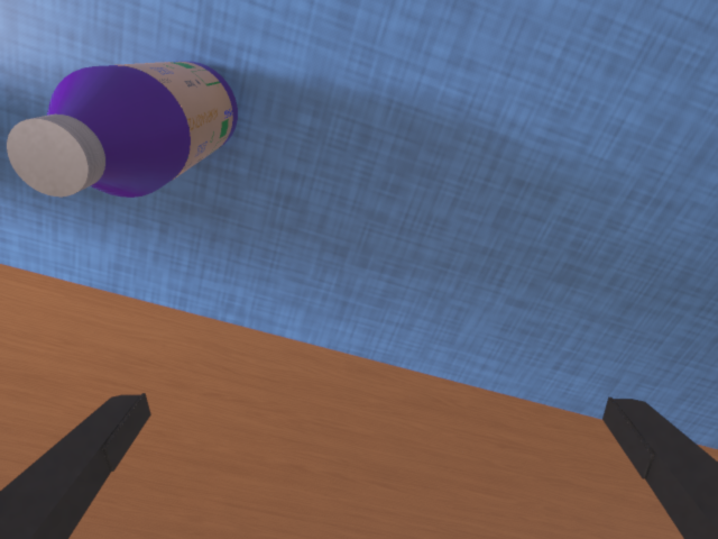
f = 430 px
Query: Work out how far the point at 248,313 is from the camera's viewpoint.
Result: 397 mm.
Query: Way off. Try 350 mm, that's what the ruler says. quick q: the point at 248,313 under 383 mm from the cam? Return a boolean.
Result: True
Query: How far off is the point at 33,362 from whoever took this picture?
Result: 1211 mm.
